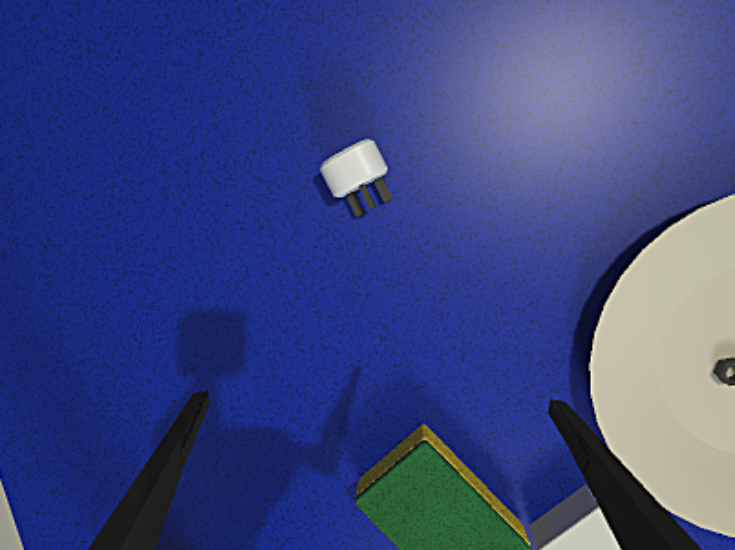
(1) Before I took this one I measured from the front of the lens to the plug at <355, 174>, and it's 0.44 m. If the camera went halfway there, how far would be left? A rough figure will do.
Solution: 0.22 m
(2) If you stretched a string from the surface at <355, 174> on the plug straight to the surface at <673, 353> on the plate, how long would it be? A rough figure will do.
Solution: ~0.33 m
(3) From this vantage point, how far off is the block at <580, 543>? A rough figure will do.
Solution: ~0.49 m
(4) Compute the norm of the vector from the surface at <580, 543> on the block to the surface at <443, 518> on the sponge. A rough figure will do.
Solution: ~0.13 m
